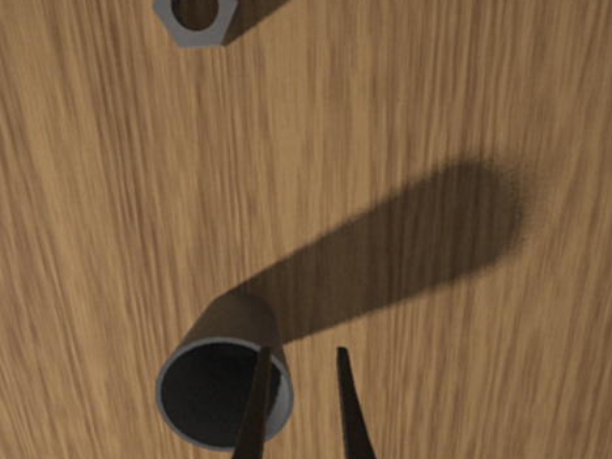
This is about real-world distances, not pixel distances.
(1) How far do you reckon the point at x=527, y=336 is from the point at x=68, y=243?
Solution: 32.2 cm.
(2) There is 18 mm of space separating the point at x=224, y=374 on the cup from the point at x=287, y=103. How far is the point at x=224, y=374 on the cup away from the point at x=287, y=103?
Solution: Roughly 18 cm. The 18 mm figure must have the wrong number or unit.
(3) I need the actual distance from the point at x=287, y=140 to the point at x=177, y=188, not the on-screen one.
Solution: 7.5 cm.
